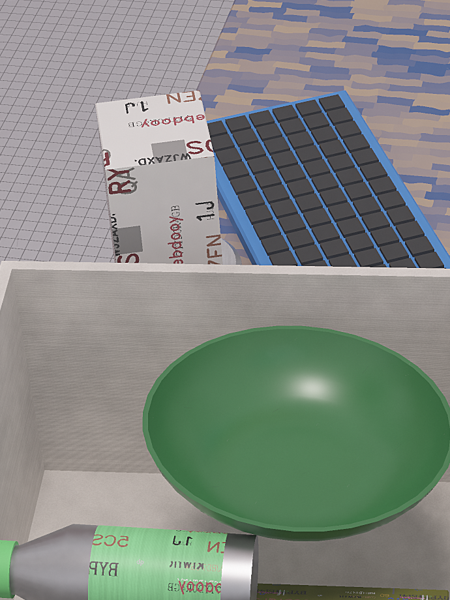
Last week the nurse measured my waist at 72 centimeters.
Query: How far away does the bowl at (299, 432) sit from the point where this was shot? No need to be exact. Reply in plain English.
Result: I'd estimate 117 centimeters.
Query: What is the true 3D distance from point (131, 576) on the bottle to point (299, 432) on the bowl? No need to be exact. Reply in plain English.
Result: It's about 16 centimeters.
